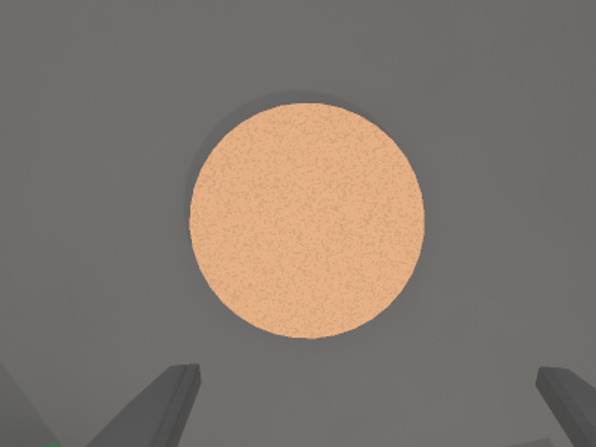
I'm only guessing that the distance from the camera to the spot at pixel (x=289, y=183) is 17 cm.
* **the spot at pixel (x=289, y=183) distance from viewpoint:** 19 cm
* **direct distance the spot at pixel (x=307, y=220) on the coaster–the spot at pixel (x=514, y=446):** 13 cm
